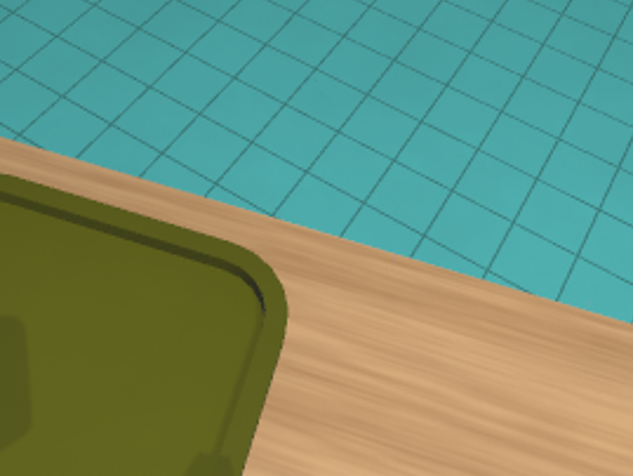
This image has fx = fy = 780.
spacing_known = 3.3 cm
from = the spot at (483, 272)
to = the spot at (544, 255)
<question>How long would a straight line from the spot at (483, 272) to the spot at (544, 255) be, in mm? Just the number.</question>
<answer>33</answer>
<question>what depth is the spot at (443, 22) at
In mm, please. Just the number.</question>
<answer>466</answer>
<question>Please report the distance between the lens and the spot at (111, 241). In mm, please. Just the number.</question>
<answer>345</answer>
